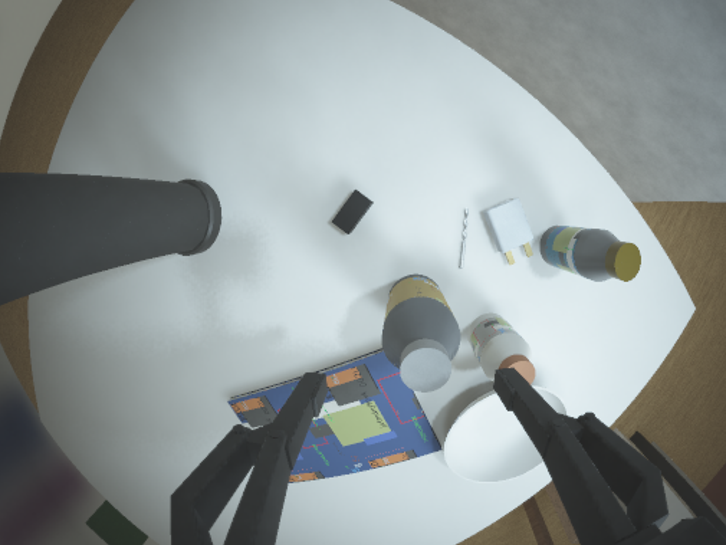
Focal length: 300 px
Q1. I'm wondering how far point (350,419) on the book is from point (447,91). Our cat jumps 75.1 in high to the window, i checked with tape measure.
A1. 15.2 in

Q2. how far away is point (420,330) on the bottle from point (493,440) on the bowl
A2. 10.6 in

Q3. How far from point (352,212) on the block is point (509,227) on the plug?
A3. 6 in

